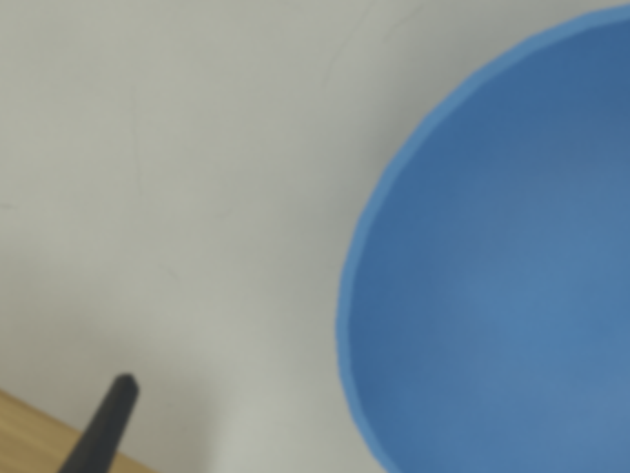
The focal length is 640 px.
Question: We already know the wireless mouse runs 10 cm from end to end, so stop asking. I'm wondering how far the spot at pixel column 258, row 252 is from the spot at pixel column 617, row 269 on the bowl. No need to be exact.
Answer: Roughly 11 cm

